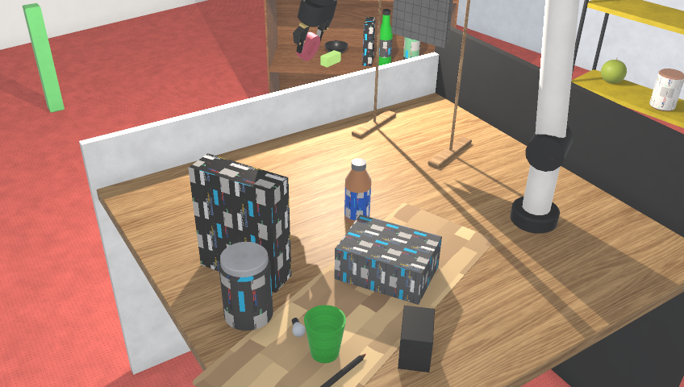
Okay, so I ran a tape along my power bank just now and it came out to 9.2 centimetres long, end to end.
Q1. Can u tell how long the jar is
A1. 15.2 centimetres

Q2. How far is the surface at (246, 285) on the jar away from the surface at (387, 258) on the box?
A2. 26.7 centimetres

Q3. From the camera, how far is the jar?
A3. 110.7 centimetres

